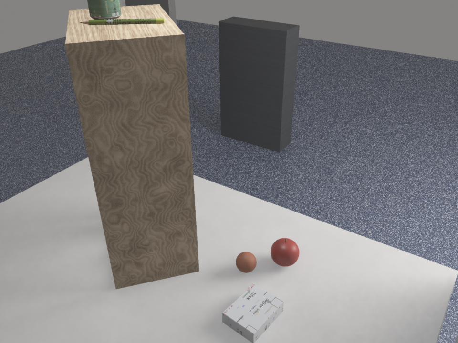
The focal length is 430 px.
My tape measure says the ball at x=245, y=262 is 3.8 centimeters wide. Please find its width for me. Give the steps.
Actual span ≈ 3.8 cm (your figure)
There's nothing to calculate: the width is 3.8 cm.
